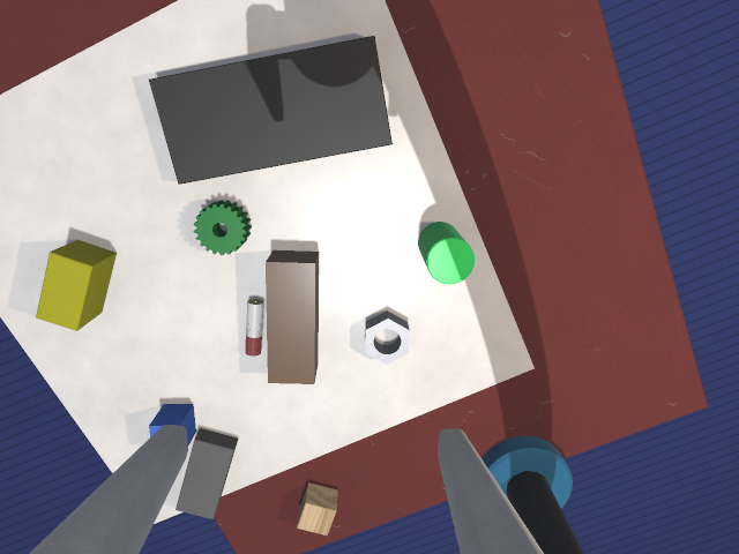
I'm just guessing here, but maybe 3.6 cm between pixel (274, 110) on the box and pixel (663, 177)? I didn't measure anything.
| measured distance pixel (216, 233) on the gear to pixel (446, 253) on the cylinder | 19 cm |
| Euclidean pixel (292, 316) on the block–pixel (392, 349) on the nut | 9.9 cm |
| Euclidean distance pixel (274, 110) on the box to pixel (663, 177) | 95.1 cm |
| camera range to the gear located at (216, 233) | 43.7 cm |
